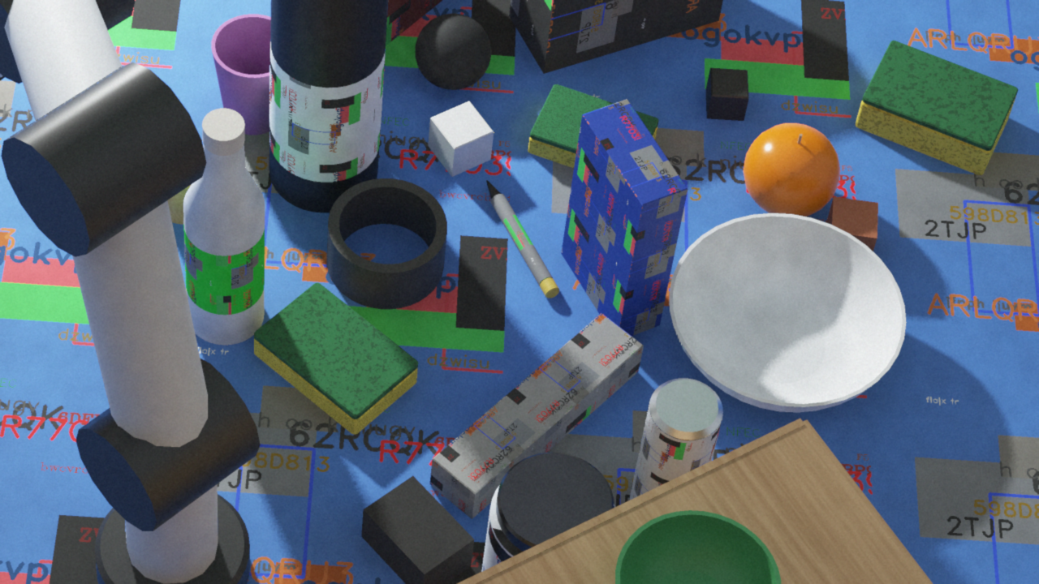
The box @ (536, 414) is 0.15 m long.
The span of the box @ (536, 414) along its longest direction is 0.15 m.
